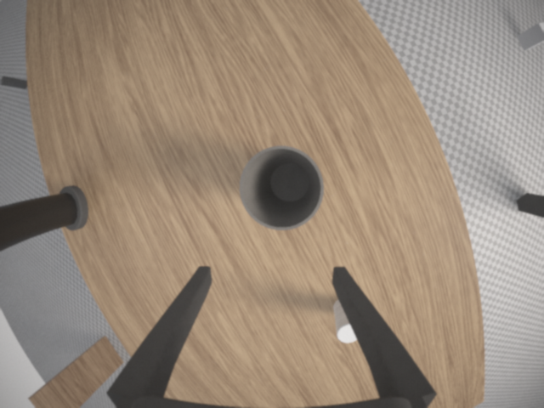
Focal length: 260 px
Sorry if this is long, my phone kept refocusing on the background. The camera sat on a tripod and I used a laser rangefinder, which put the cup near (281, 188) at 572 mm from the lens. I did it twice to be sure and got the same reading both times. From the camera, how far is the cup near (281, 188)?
572 mm.
